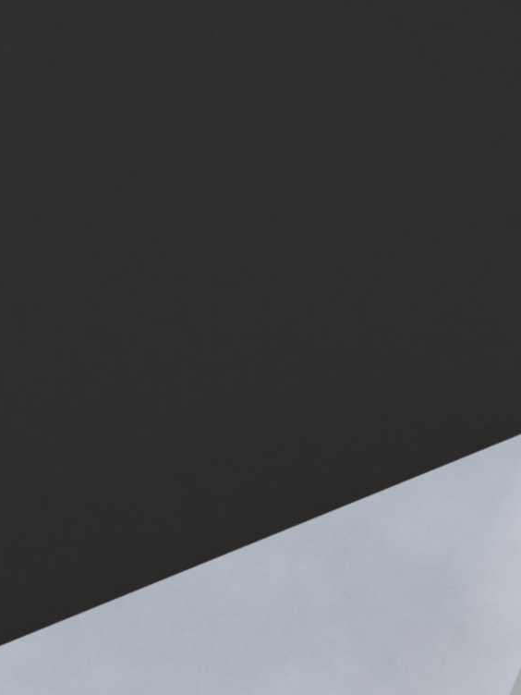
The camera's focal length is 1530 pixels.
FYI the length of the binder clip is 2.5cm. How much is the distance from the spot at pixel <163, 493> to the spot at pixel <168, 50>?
11.1cm.
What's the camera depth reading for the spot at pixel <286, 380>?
33.7cm.
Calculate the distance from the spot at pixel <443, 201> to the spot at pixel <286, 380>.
5.2cm.
